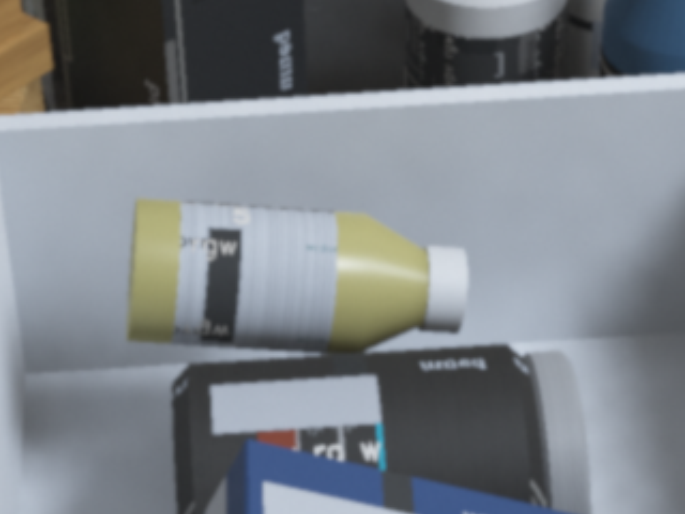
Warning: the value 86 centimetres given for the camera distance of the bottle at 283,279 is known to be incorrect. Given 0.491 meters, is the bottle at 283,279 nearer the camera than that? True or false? false
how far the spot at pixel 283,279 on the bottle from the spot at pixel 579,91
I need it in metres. 0.14
